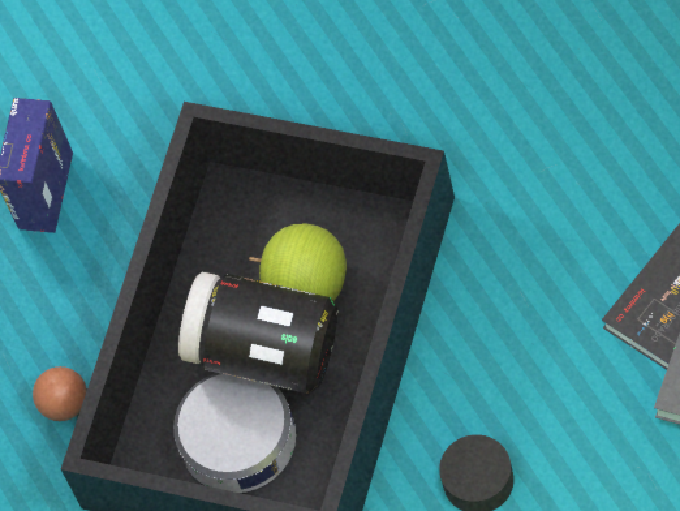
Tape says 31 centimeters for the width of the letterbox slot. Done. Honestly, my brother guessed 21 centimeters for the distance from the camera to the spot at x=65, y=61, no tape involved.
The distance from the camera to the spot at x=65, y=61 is 270 centimeters.
